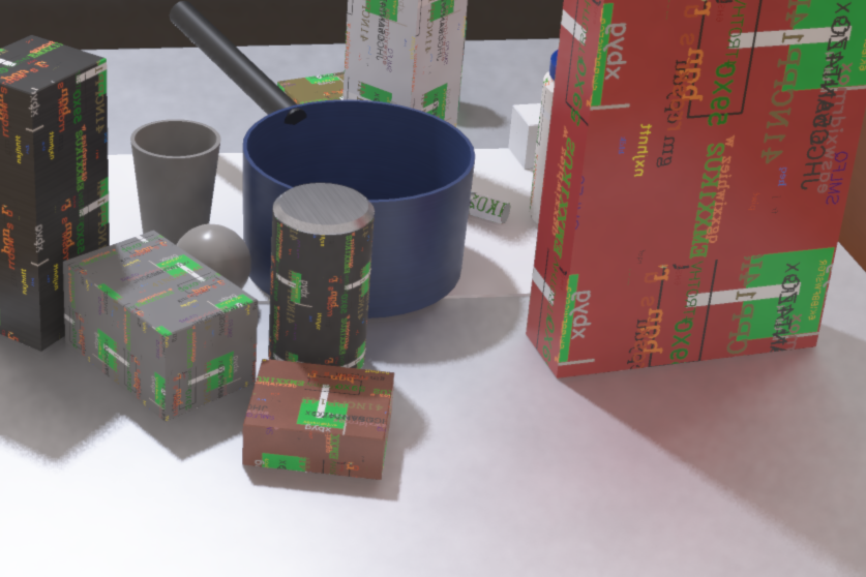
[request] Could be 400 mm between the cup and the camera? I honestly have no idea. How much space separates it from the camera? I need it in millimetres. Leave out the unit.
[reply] 1206
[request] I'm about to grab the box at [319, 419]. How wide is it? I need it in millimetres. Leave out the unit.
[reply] 87
